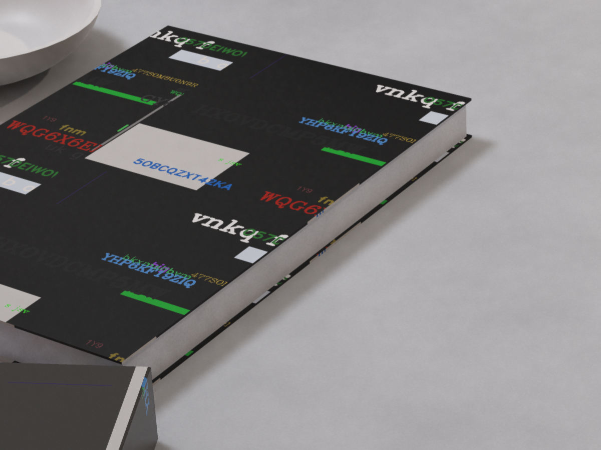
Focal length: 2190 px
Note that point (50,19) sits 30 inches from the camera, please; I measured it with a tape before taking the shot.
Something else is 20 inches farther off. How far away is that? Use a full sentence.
That would be 50 inches.
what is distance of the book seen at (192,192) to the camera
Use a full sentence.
The scene depth at the book seen at (192,192) is 24.8 inches.
